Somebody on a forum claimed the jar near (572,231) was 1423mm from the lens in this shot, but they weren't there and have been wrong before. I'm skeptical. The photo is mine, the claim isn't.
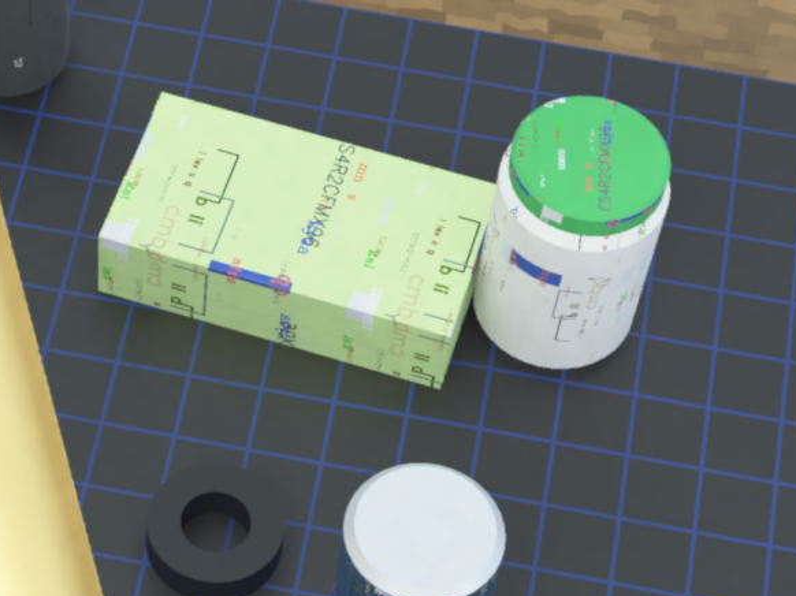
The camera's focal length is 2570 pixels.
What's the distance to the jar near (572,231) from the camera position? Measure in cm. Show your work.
Real span ≈ 7.5 cm
Edges: (491, 207), (651, 256)
Apparent span = √((651 - 491)² + (256 - 207)²) = 167 px
Distance from the camera = focal length · real span / apparent span = 2570 · 7.5 / 167 = 115.4 cm
